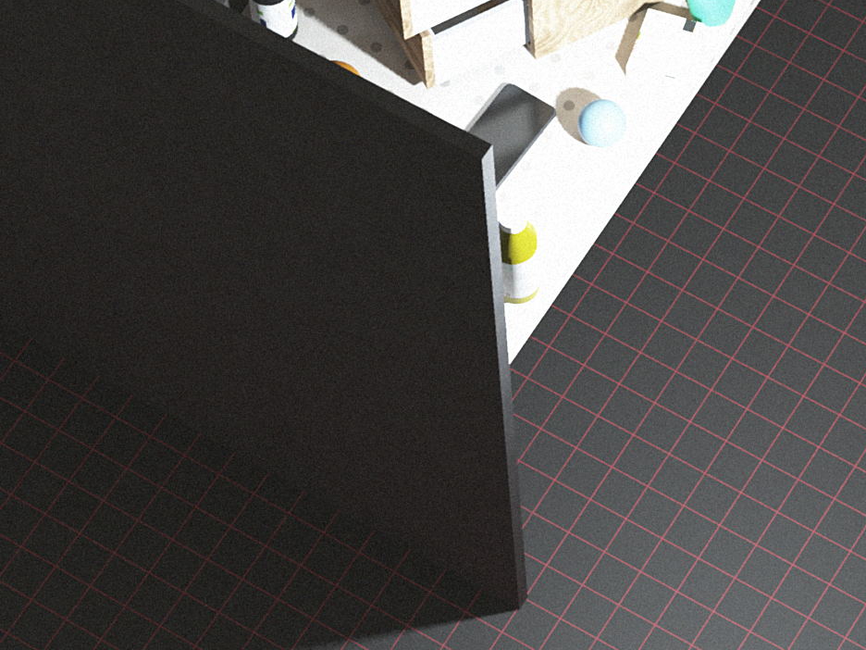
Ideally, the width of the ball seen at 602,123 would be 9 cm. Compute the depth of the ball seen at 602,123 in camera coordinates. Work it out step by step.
True size ≈ 5.6 cm
Endpoints: (577, 123), (626, 123)
Apparent size = 626 - 577 = 49 px
Focal length ≈ 4010 px
Depth = focal length * true size / apparent size = 4010 * 5.6 / 49 = 458.3 cm
